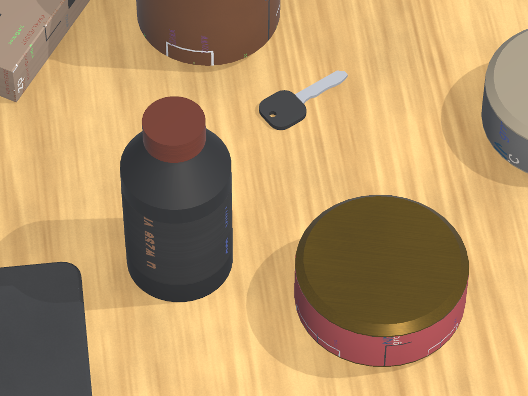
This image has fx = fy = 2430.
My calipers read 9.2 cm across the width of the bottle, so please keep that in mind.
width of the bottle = 9.2 cm
